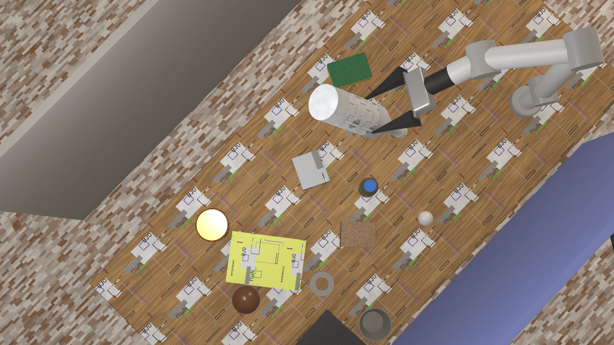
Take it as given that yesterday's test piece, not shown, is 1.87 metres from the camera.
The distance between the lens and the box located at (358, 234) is 2.04 metres.
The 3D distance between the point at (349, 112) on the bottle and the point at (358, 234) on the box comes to 0.43 metres.
